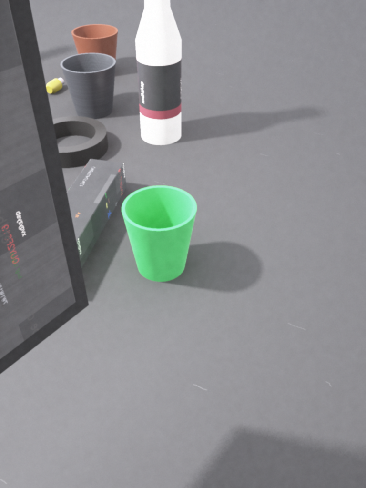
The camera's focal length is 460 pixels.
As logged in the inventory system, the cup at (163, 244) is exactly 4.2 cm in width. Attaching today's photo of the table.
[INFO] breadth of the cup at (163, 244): 4.2 cm
